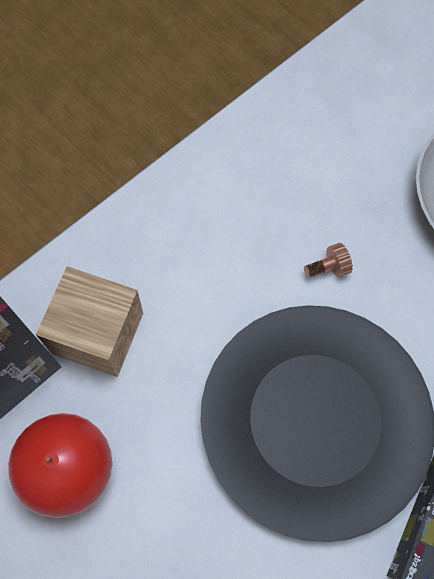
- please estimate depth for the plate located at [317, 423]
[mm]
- 538 millimeters
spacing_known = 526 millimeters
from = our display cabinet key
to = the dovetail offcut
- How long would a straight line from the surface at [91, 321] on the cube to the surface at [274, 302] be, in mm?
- 166 millimeters
